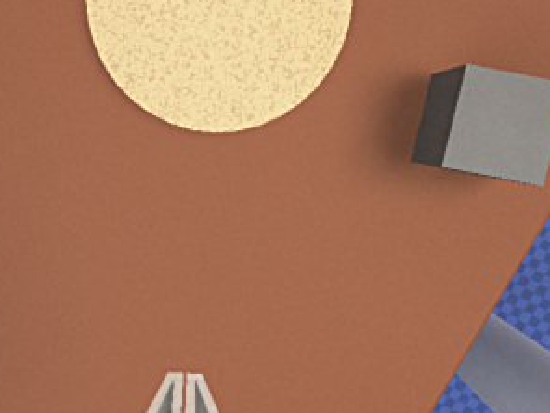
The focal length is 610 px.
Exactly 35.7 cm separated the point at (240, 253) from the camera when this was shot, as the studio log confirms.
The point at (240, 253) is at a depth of 35.7 cm.
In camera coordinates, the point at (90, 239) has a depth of 34.8 cm.
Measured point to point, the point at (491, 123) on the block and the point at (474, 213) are 7.2 cm apart.
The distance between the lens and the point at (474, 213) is 36.7 cm.
